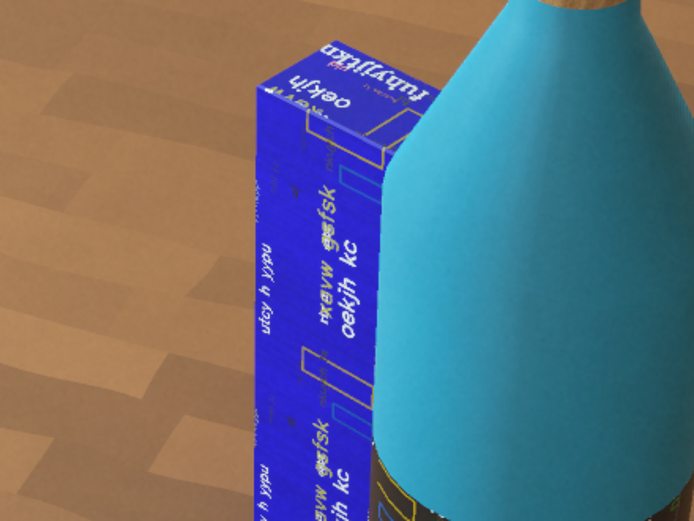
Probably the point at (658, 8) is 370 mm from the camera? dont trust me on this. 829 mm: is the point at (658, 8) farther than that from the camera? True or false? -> True.
